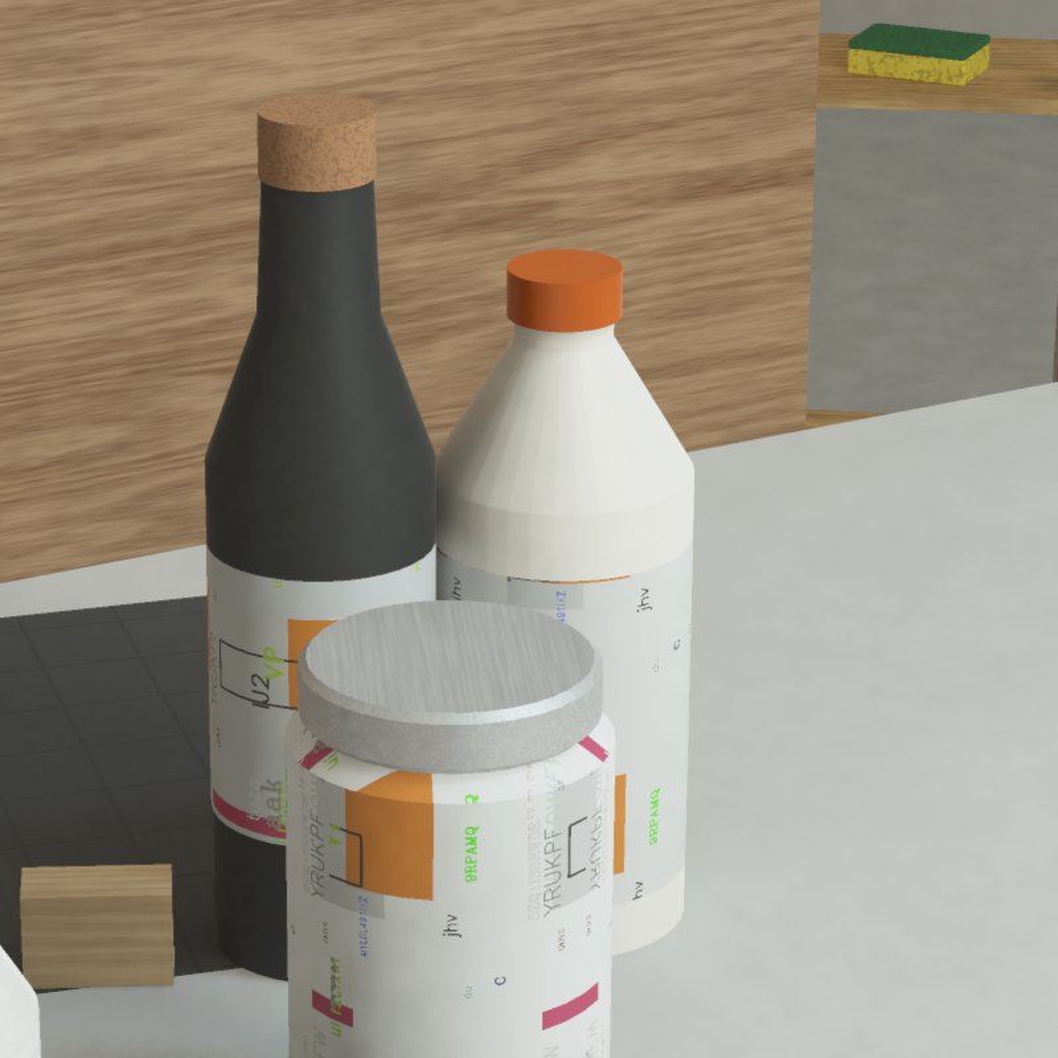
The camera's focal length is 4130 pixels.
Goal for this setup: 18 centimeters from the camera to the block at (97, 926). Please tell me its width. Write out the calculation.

Distance from the camera: about 108.9 cm
Edge pixels: (22, 928), (172, 924)
Size in the image = sqrt((172 - 22)^2 + (928 - 924)^2) = 150 px
True size = distance from the camera * size in the image / focal length = 108.9 * 150 / 4130 = 4.0 cm
